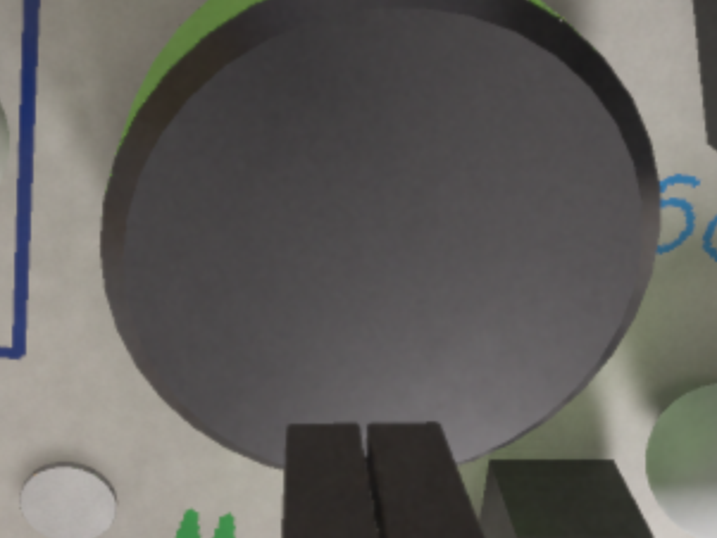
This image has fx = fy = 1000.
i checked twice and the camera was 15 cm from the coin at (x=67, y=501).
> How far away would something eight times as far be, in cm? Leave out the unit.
120
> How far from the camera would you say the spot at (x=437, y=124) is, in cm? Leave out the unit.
10.4
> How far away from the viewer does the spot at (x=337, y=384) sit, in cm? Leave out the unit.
11.7
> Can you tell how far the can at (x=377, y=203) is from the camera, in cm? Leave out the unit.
10.7
